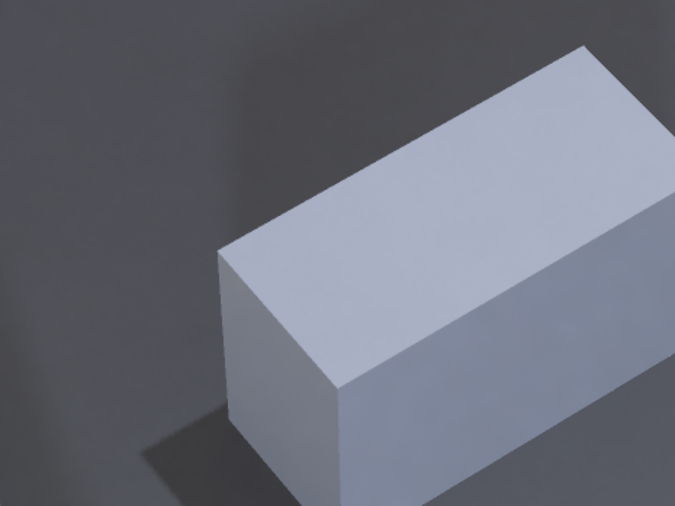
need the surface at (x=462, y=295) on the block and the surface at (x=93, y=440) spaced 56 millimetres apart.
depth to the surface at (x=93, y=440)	473 millimetres
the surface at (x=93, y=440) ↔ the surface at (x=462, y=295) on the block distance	60 millimetres
